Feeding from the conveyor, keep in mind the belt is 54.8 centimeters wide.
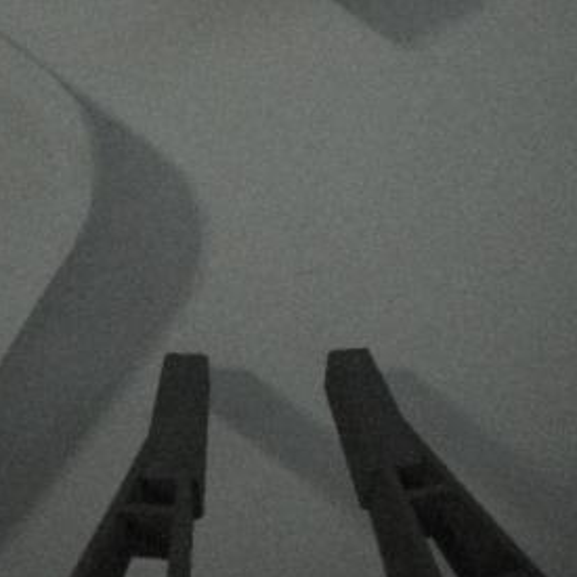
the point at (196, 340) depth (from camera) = 11.6 centimeters
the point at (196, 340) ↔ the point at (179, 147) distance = 4.9 centimeters
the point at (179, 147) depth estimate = 10.1 centimeters
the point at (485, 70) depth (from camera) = 12.1 centimeters
